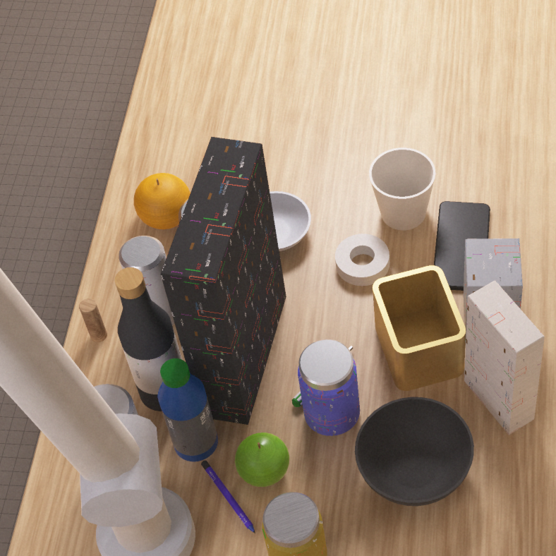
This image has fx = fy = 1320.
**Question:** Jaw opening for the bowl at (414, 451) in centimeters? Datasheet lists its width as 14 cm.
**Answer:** 14

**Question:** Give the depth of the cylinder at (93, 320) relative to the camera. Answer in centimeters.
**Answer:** 165

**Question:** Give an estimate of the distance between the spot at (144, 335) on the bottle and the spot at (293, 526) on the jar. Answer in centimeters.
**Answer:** 28

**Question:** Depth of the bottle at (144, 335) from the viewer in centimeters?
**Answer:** 150

